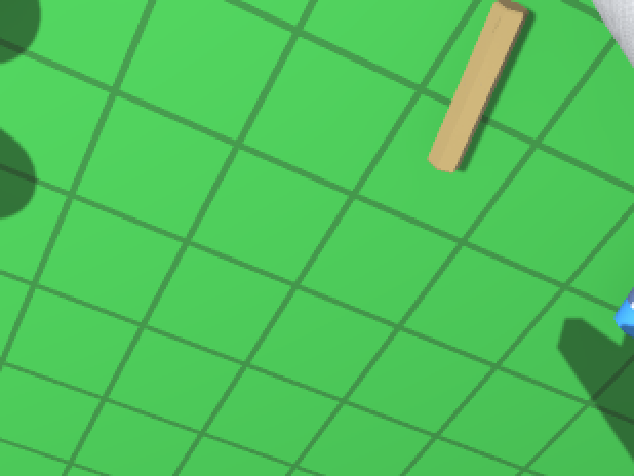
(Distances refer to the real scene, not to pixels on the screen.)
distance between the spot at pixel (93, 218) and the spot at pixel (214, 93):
6 cm
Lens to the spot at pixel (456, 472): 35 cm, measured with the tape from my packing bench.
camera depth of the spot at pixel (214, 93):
26 cm
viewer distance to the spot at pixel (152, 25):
25 cm
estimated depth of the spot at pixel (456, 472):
35 cm
